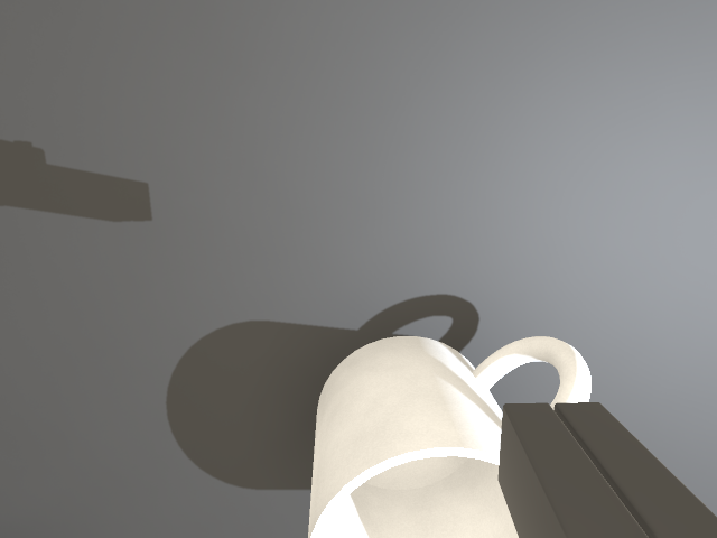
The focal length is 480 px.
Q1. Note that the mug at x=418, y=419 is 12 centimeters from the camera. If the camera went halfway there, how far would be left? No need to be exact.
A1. 6 centimeters.

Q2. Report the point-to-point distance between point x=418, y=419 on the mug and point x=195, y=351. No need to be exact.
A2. 9 centimeters.

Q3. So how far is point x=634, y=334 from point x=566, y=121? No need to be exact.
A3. 8 centimeters.

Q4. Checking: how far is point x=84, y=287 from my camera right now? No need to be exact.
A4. 16 centimeters.

